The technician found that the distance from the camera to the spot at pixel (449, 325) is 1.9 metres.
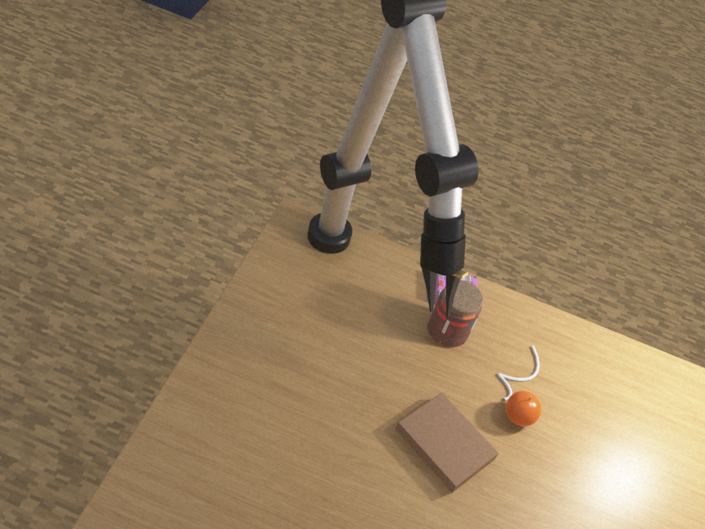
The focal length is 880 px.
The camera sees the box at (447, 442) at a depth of 1.8 metres.
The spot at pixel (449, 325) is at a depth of 1.9 metres.
